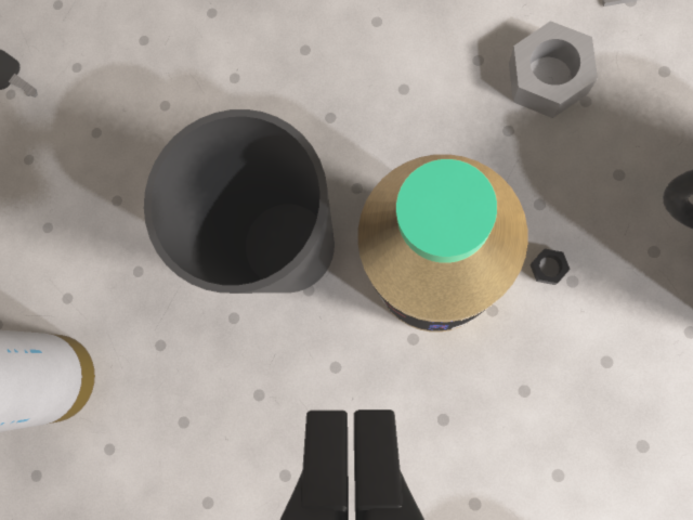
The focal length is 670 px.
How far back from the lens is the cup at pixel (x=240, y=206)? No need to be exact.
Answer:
Depth: 0.34 m.
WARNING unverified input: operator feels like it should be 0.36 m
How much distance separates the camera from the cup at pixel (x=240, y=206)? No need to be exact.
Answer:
Looks like 0.34 m.
